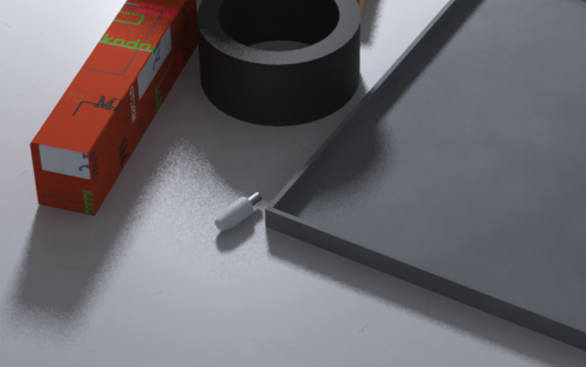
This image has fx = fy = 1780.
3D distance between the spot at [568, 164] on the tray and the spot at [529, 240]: 7.3 centimetres.
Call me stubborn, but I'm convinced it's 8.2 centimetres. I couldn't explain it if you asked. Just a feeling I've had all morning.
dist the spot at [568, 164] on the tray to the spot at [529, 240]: 7.3 centimetres.
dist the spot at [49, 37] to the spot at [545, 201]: 35.2 centimetres.
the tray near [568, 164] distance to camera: 106.7 centimetres.
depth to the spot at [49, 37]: 117.4 centimetres.
